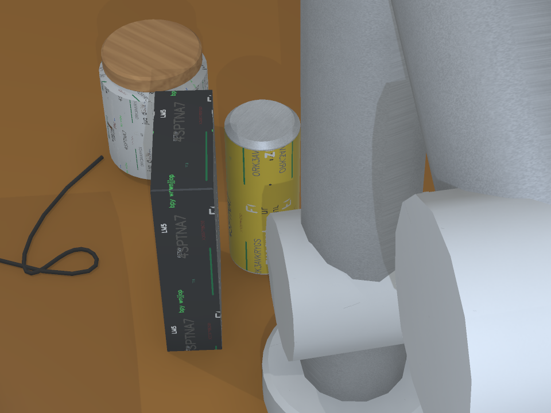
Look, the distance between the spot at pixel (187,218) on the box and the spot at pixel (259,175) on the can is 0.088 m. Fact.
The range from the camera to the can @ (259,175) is 0.823 m.
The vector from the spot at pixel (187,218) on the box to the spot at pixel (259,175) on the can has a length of 0.088 m.
